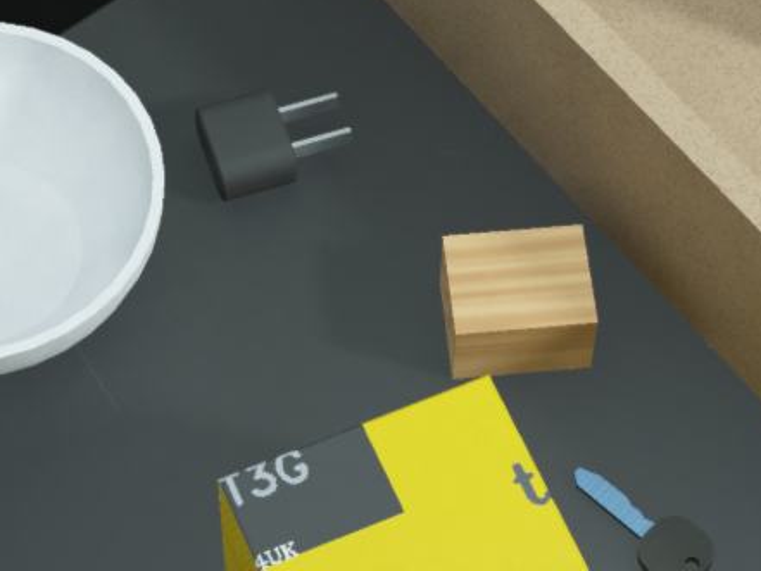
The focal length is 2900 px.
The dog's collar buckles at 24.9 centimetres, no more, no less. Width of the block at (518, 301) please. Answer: 4.1 centimetres
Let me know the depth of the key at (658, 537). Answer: 78.8 centimetres
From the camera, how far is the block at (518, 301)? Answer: 79.9 centimetres
